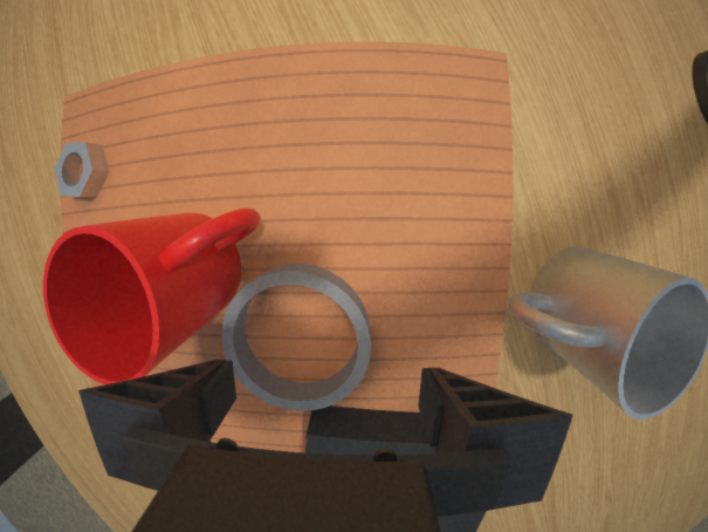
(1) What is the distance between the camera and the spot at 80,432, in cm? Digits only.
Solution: 25.4
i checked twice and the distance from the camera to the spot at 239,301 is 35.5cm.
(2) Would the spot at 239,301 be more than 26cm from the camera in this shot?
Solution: yes
